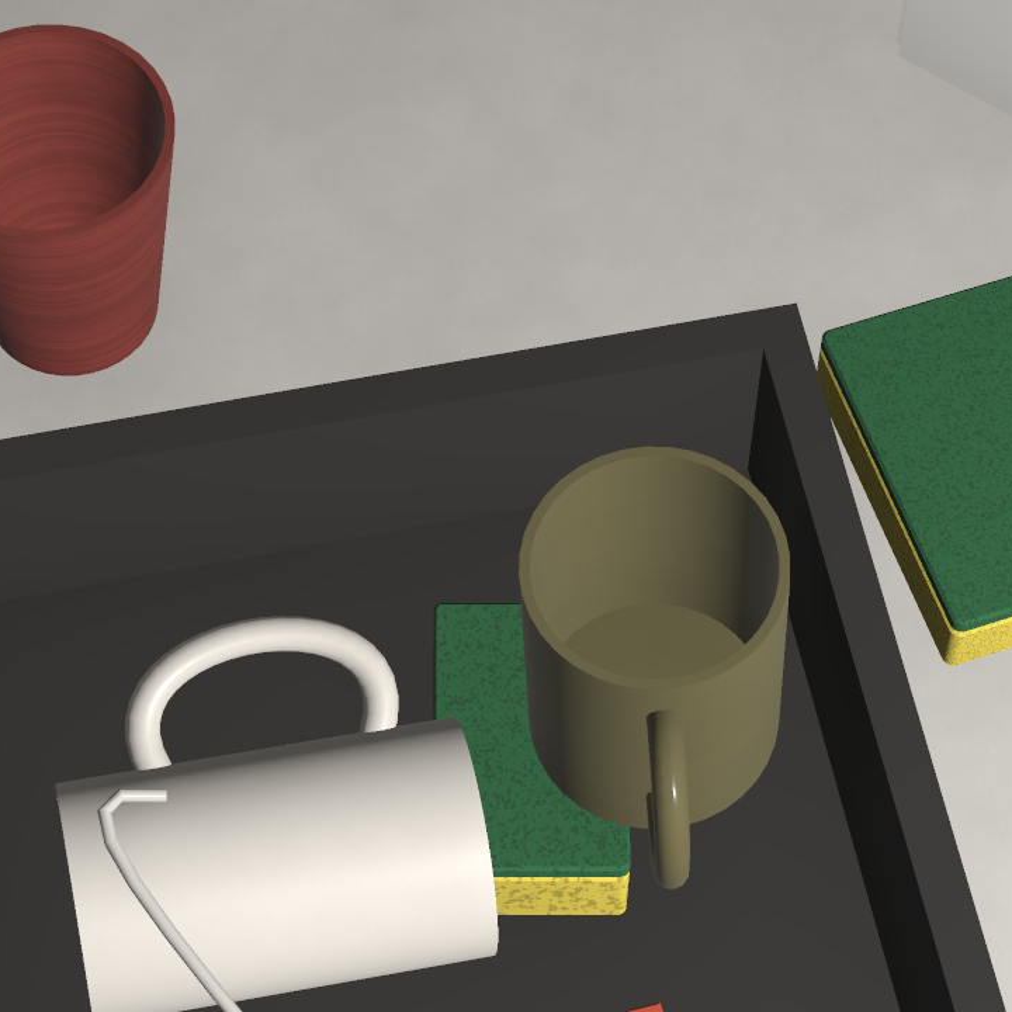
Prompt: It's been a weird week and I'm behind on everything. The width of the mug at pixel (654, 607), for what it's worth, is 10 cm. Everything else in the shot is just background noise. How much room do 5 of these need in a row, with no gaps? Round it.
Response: It works out to 50 cm.

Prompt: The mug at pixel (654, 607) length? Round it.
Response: It's 17 cm long.

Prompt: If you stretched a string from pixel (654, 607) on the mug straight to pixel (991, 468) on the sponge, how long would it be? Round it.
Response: I get 17 cm.

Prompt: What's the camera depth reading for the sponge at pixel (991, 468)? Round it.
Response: Depth: 163 cm.

